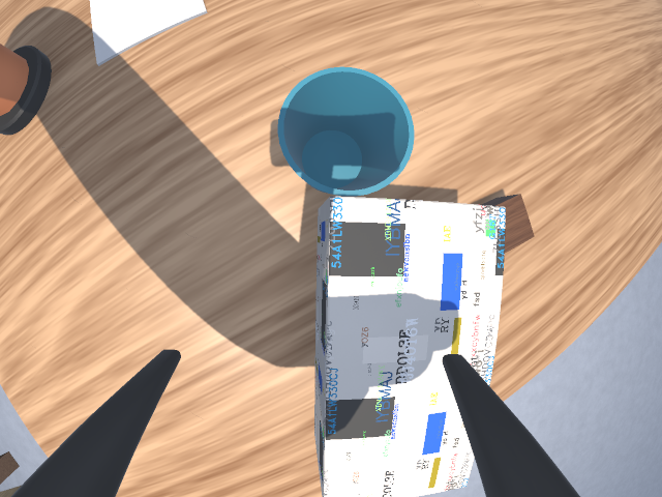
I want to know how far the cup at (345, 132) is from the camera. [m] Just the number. 0.236
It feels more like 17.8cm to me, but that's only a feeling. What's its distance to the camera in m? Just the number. 0.236
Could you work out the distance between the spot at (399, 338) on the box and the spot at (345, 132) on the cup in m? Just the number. 0.151
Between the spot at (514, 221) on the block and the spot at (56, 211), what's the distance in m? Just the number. 0.37
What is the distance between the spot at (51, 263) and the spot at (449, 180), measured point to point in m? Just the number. 0.344
